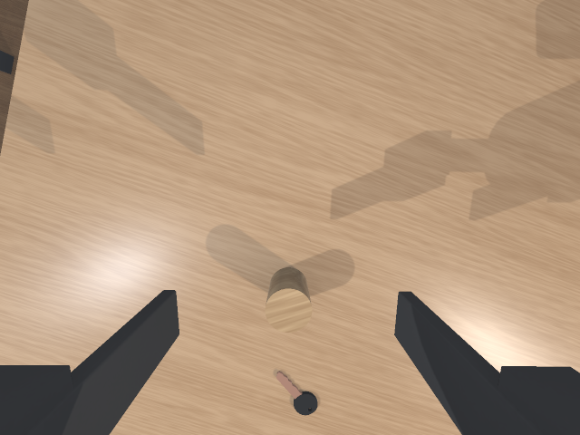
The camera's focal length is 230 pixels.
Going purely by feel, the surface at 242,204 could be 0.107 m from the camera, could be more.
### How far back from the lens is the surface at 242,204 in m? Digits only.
0.19

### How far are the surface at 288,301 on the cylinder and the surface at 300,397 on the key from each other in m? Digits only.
0.122

